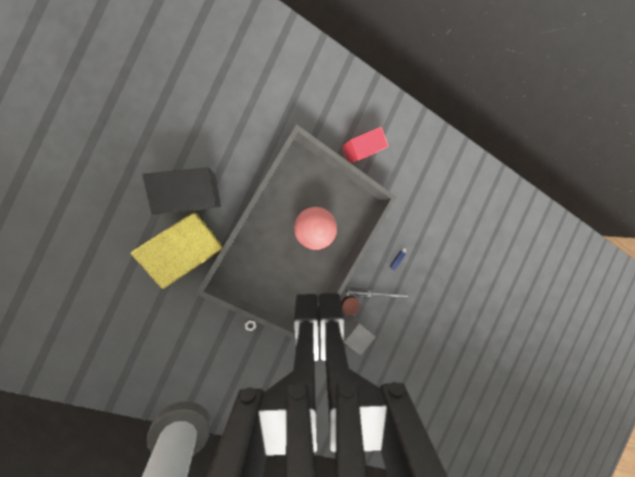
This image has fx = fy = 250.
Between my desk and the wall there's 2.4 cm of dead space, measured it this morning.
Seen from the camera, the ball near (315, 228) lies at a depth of 36.8 cm.
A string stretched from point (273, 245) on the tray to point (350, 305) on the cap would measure 17.6 cm.
